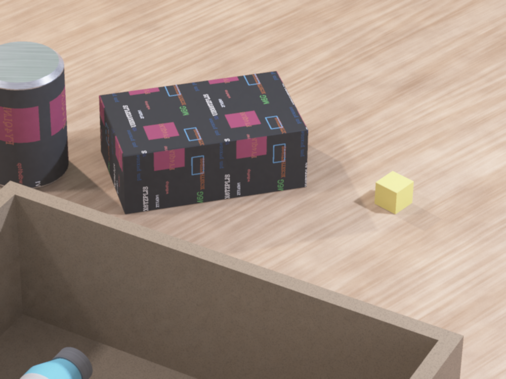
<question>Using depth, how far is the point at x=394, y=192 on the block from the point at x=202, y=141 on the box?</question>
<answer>17 cm</answer>
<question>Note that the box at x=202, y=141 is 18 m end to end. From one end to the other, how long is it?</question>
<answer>Roughly 18 cm. The 18 m figure must have the wrong number or unit.</answer>
